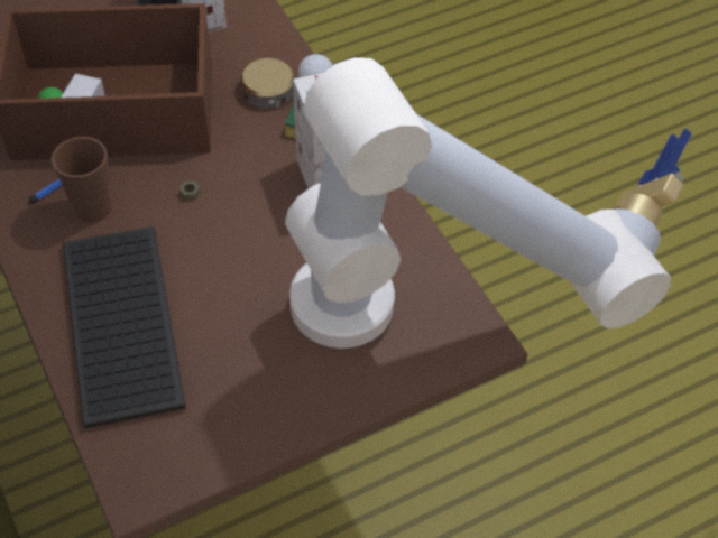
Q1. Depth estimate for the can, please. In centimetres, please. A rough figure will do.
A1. The can sits 181 centimetres from the camera.

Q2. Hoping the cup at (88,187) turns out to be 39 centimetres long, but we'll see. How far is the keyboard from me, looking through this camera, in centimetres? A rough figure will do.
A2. The camera is separated from the keyboard by 156 centimetres.

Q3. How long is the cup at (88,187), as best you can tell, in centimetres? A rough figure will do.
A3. The true length of the cup at (88,187), not its pixel size, is 12 centimetres.

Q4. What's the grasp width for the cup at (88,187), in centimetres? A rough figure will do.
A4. In reality, the cup at (88,187) is 7 centimetres wide.

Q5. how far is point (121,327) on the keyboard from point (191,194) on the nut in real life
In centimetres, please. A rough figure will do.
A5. The direct distance between point (191,194) on the nut and point (121,327) on the keyboard works out to 25 centimetres.

